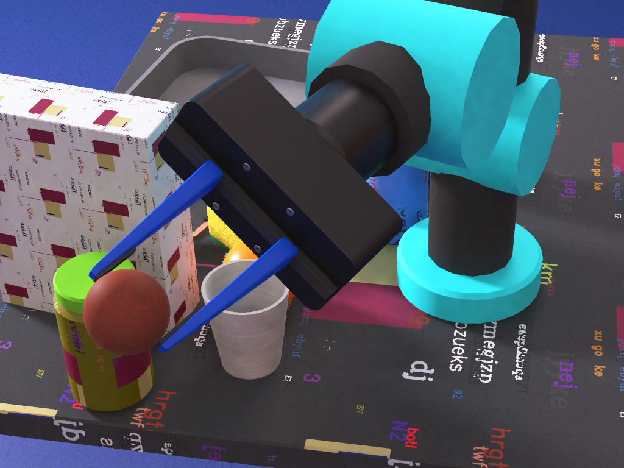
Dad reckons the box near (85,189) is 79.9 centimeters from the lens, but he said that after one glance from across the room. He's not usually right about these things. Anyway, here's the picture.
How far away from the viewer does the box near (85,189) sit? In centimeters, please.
about 98.3 centimeters

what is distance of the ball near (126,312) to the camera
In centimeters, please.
about 57.4 centimeters

